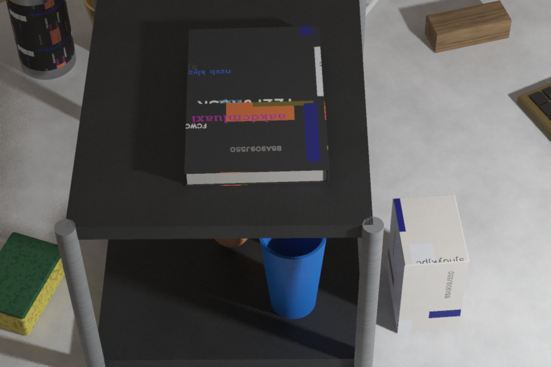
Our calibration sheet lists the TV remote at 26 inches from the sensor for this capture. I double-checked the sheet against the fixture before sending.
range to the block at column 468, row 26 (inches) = 61.1
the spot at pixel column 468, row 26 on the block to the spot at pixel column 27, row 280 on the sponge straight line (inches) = 24.6
